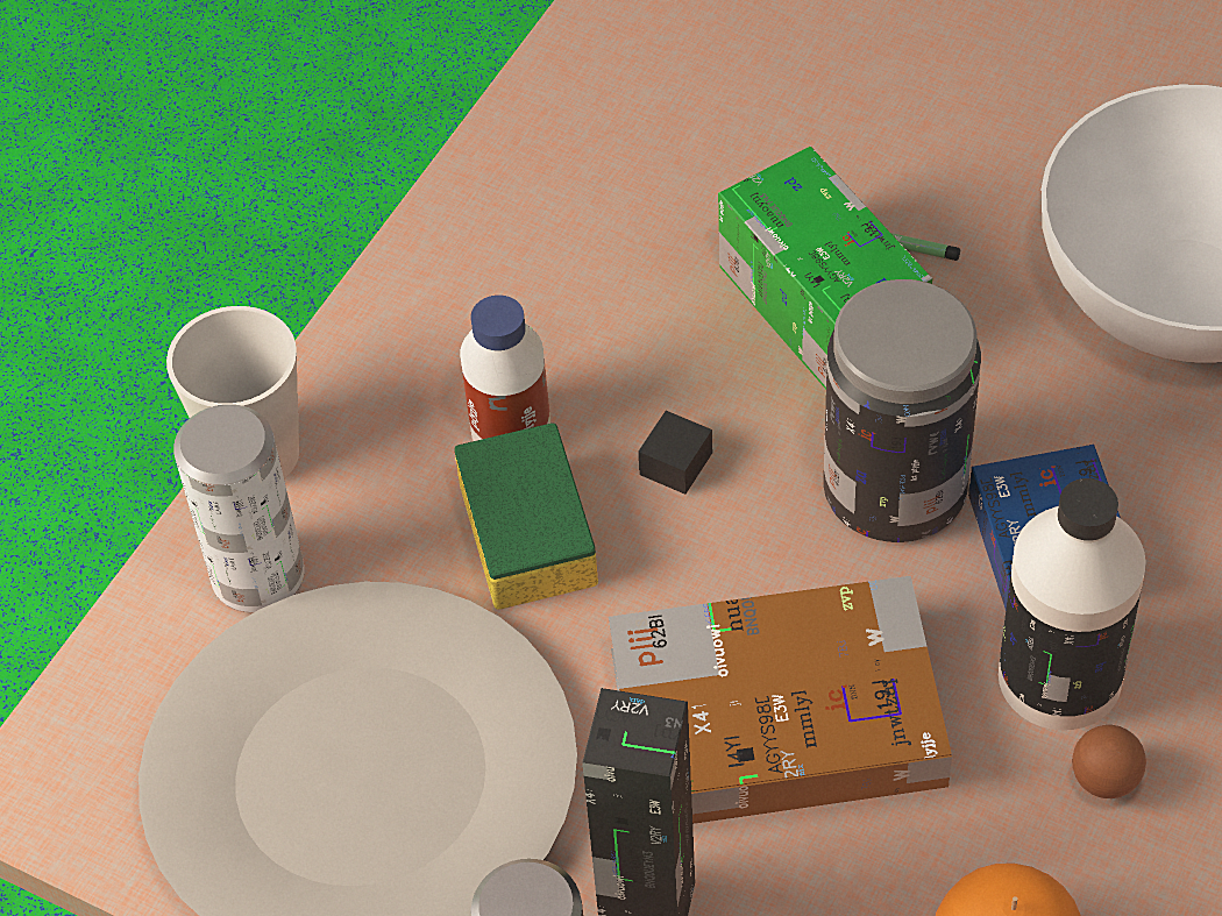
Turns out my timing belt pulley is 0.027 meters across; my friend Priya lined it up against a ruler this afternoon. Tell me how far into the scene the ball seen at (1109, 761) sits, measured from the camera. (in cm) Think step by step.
Real span ≈ 3.9 cm
Opposite edges: (1072, 761), (1145, 761)
Span in pixels = 1145 - 1072 = 73 px
Focal length ≈ 2820 px
Depth = focal length × real span / span in pixels = 2820 × 3.9 / 73 = 150.7 cm
